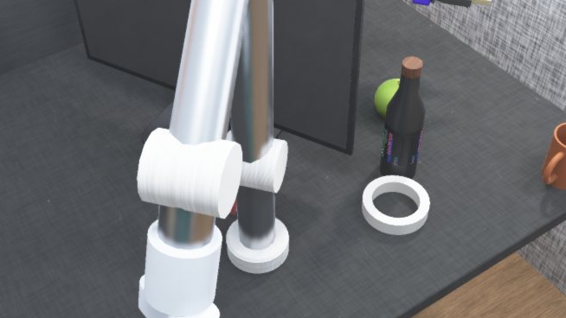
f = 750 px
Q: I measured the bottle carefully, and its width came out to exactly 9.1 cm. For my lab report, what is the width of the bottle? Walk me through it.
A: Actual size ≈ 9.1 cm (from the question)
Answer: 9.1 cm
